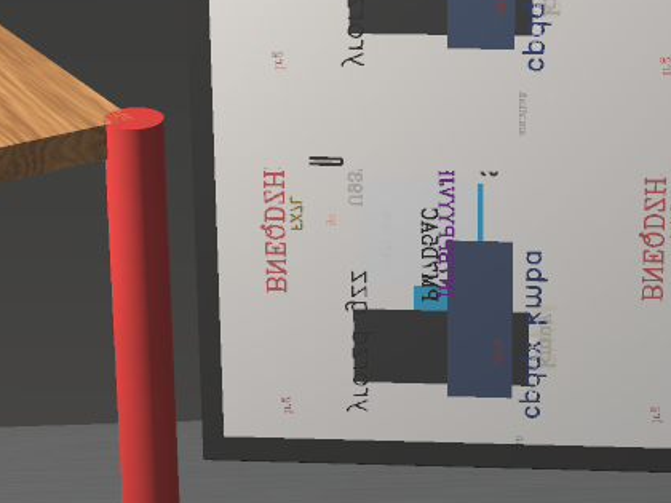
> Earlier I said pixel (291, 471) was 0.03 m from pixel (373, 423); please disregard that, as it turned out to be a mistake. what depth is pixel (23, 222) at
3.35 m
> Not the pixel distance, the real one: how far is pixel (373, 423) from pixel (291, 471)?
0.2 m
